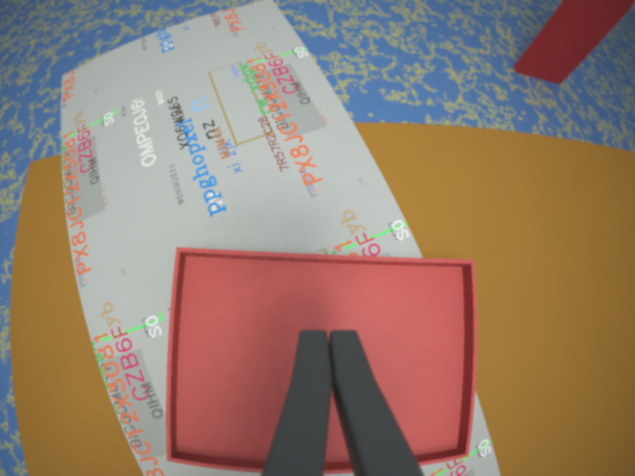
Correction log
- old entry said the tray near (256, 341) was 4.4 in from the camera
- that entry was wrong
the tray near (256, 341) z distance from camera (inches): 7.3
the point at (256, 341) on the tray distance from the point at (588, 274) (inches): 11.5
